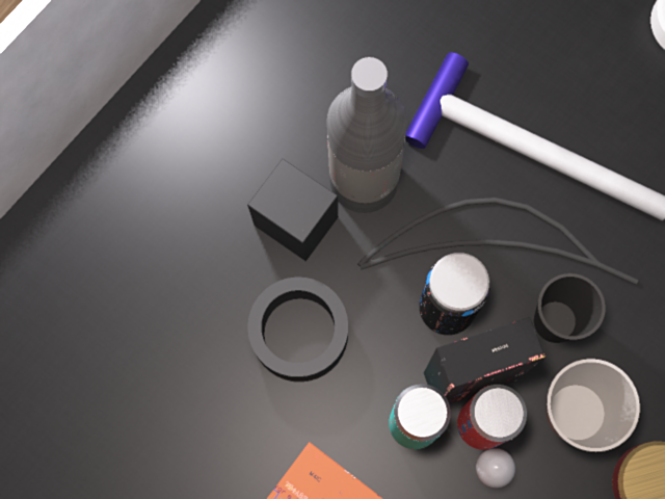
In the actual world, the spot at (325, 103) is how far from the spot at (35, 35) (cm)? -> about 32.8cm
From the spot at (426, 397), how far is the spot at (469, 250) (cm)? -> about 22.7cm
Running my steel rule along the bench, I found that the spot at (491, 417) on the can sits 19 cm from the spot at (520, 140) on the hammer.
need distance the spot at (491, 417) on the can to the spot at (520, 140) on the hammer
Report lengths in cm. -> 19cm
